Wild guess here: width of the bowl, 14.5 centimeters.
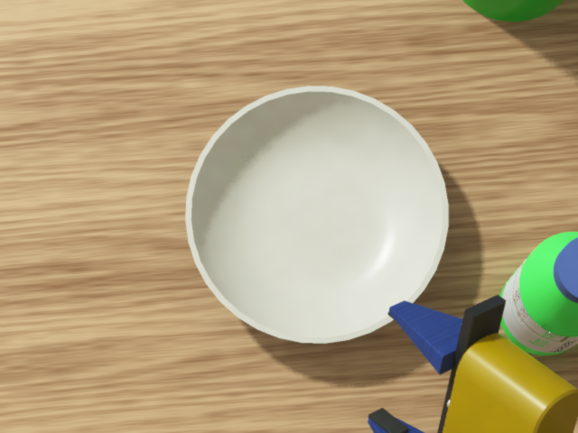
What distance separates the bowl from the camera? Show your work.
Physical size ≈ 13.6 cm
Endpoints: (186, 208), (447, 220)
Apparent size = √((447 - 186)² + (220 - 208)²) = 261 px
Focal length ≈ 1560 px
Distance = focal length × physical size / apparent size = 1560 × 13.6 / 261 = 81.3 cm
